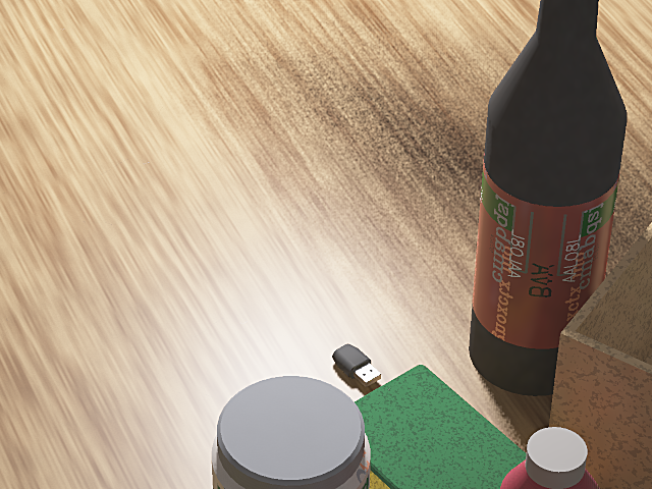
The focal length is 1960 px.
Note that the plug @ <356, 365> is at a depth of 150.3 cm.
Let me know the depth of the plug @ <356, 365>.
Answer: 150.3 cm
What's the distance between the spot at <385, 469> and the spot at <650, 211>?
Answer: 40.5 cm
